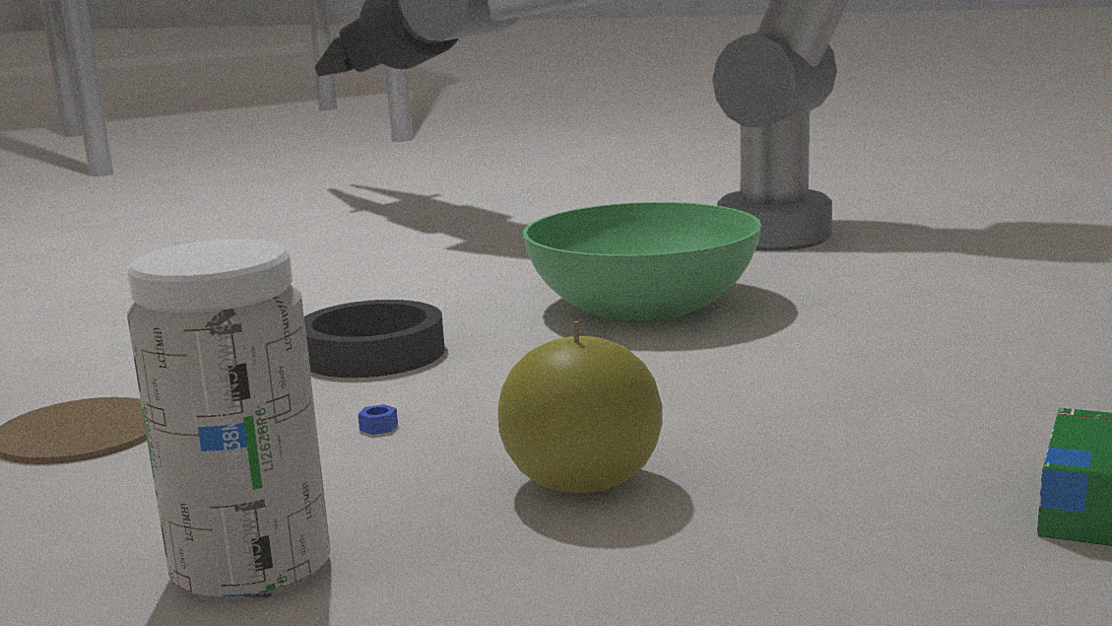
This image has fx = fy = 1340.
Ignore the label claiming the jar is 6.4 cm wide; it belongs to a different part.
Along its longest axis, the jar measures 15.3 cm.
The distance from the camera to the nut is 75 cm.
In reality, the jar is 6.9 cm wide.
